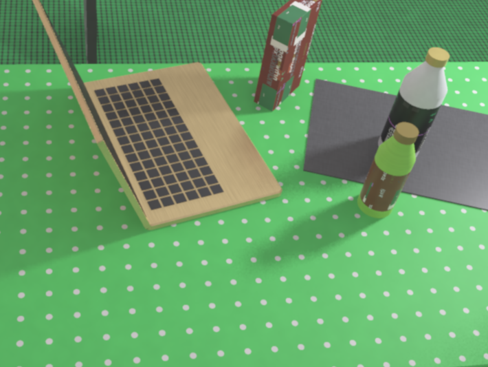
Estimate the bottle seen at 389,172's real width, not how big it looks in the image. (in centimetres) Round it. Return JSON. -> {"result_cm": 5}
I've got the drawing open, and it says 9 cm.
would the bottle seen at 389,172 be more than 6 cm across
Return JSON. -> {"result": true}
